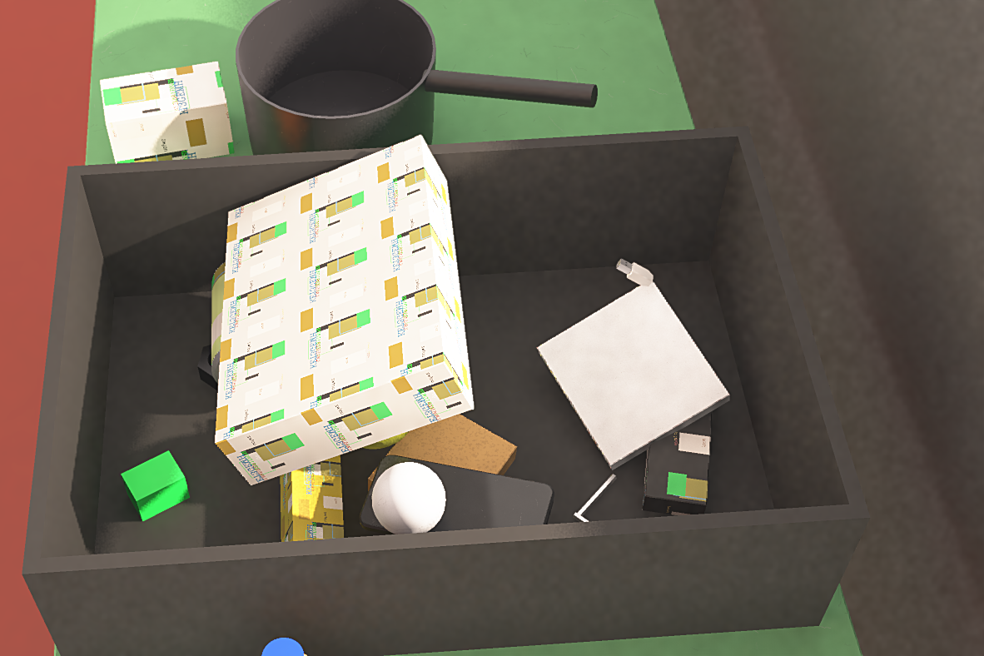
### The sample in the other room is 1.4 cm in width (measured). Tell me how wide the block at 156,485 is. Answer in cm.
4.7 centimeters.

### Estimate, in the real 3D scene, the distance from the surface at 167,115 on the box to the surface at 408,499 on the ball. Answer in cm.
55.2 centimeters.

